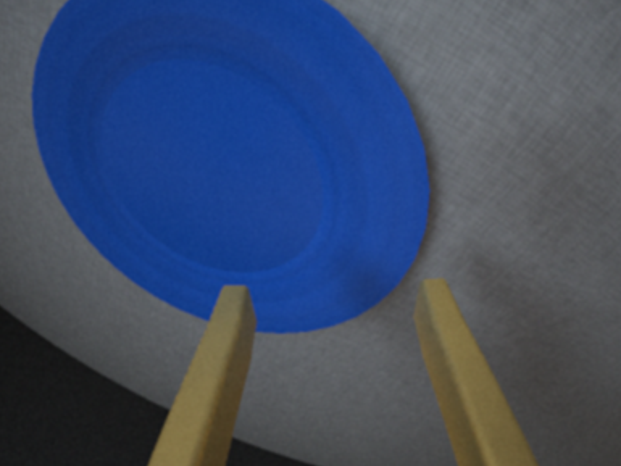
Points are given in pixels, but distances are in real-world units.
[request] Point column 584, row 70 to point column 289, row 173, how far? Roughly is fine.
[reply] Approximately 16 cm.
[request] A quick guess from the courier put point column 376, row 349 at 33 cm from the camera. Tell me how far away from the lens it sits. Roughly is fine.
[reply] Approximately 31 cm.
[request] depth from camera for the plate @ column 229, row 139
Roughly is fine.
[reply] Approximately 20 cm.
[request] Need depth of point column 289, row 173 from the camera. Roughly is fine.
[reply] Approximately 20 cm.
